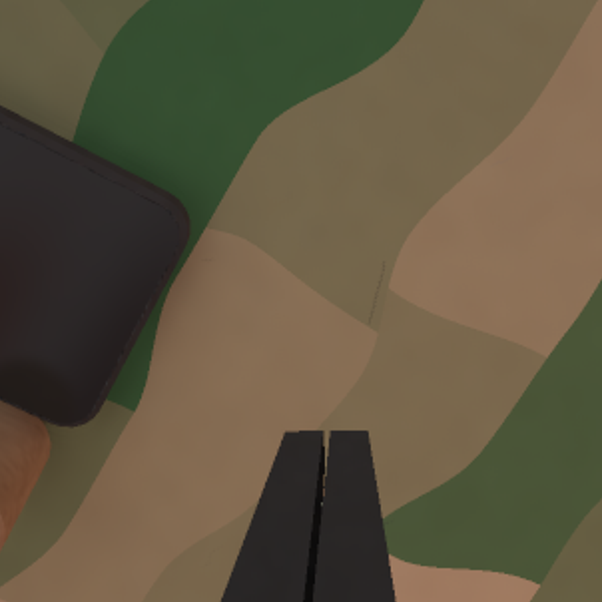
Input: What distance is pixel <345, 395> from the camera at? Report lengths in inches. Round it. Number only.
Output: 11
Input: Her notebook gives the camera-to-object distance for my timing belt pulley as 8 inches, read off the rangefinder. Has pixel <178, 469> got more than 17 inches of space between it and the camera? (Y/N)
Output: N
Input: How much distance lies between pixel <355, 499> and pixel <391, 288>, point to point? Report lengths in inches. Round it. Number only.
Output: 5
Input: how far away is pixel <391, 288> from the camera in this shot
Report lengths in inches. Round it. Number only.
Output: 11
